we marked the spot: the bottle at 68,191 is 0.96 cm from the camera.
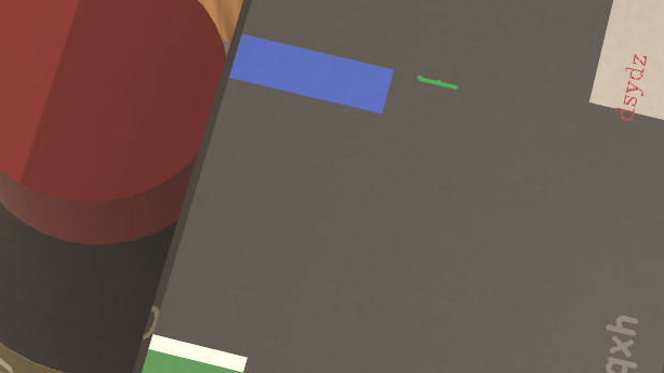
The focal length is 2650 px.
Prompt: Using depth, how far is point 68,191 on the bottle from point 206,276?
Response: Just about 8.2 cm.

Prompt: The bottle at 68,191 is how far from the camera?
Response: Roughly 29 cm. The 0.96 cm figure must have the wrong number or unit.

